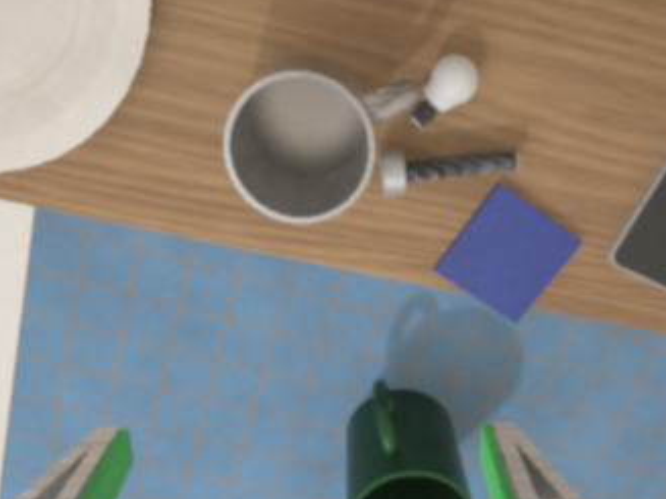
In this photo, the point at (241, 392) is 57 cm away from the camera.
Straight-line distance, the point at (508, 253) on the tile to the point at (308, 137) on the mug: 16.3 cm.
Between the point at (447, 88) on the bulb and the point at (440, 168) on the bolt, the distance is 5.2 cm.
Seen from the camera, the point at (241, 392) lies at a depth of 57 cm.
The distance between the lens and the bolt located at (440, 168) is 49 cm.
